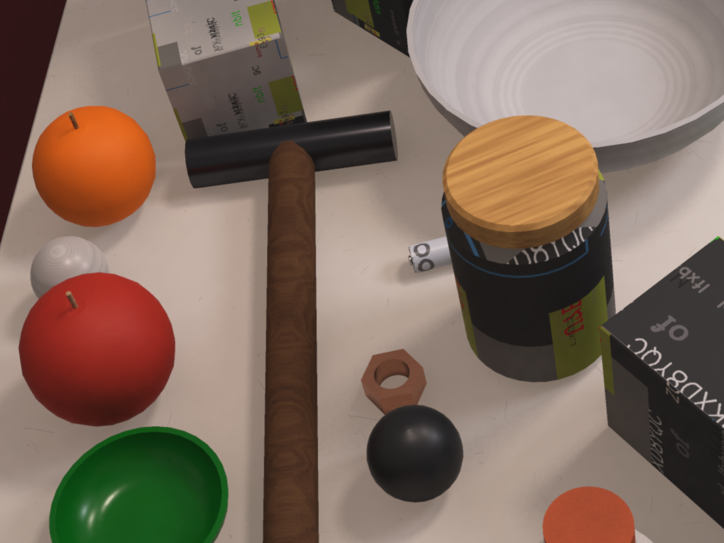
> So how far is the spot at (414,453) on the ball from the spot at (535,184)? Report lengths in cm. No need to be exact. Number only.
13
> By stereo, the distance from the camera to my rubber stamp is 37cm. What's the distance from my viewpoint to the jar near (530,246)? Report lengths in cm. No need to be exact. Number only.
64
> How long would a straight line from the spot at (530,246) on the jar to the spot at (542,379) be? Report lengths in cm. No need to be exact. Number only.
9
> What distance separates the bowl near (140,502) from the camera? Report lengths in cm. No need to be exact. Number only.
71
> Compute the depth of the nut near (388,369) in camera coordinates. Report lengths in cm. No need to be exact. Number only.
73
